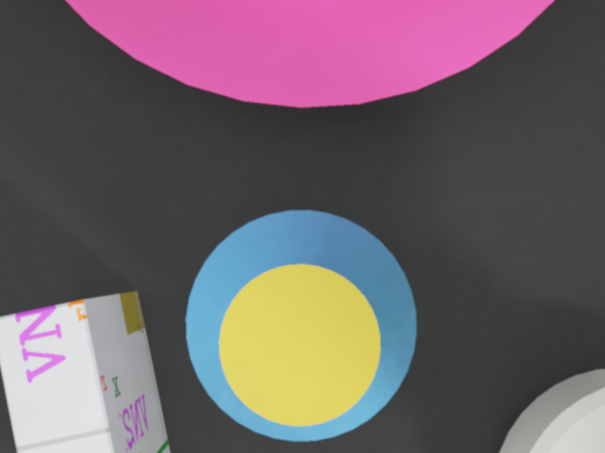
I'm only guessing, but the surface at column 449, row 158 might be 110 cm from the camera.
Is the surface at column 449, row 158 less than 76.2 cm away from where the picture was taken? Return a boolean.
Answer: true
